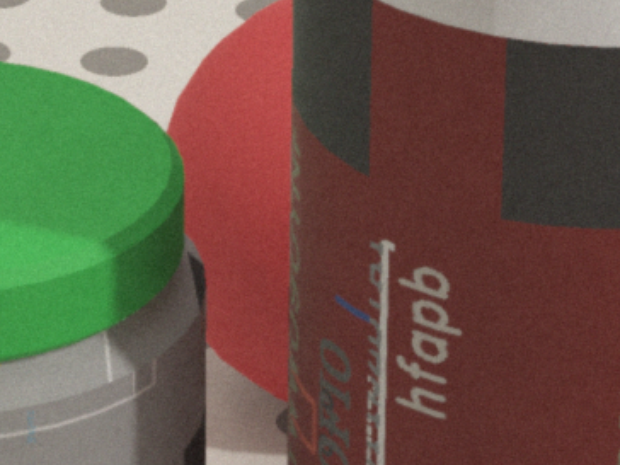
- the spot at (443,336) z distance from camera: 30.3 inches.
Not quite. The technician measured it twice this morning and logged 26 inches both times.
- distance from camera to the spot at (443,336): 26 inches.
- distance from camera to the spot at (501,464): 26.2 inches.
